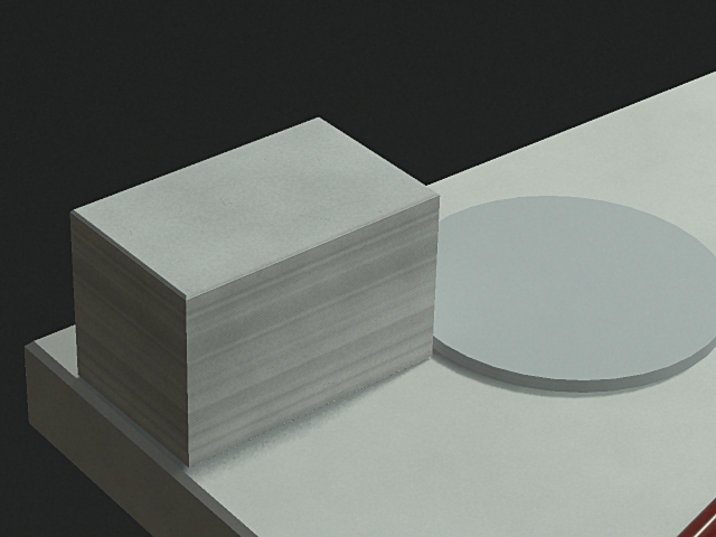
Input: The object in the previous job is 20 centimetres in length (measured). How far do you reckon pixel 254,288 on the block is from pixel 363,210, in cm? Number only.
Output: 4
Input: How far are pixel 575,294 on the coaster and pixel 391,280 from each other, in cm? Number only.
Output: 7
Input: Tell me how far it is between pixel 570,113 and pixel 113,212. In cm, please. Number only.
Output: 189
